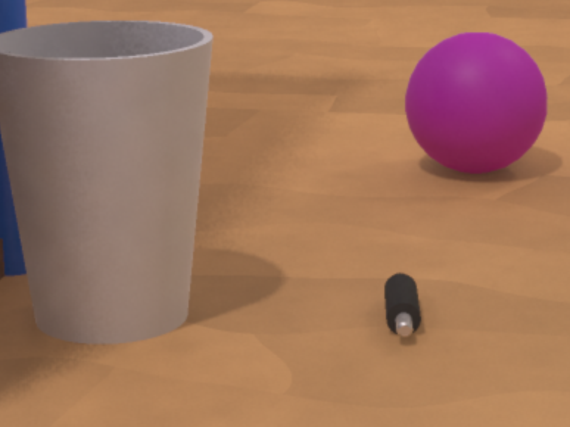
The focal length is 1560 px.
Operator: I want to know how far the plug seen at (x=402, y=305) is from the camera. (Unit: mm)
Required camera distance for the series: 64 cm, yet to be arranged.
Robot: Approximately 536 mm.
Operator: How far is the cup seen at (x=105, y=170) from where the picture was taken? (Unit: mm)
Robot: Approximately 510 mm.
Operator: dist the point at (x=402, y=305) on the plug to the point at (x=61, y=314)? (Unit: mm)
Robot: Approximately 117 mm.
